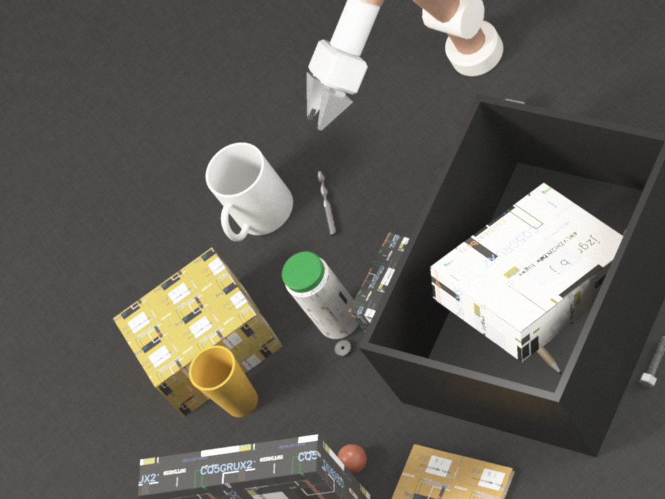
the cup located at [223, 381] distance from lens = 3.88 meters.
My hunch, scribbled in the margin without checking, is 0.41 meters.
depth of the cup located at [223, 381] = 3.88 meters.
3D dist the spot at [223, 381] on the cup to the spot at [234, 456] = 0.28 meters.
